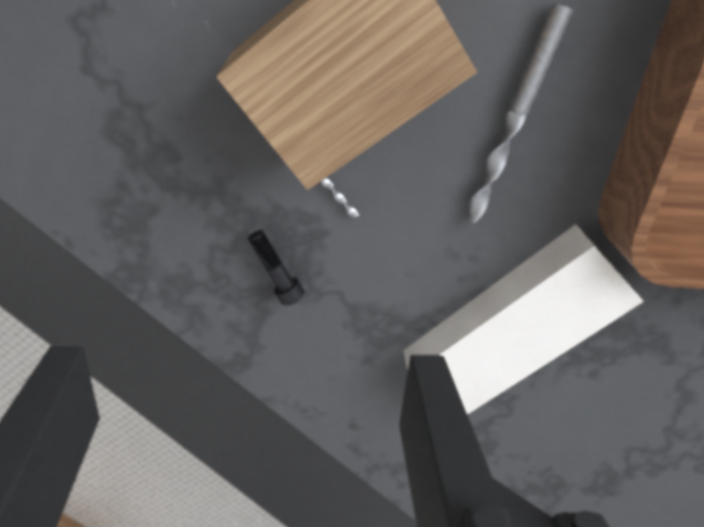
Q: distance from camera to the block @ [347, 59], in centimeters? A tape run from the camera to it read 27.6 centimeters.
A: 27.6 centimeters
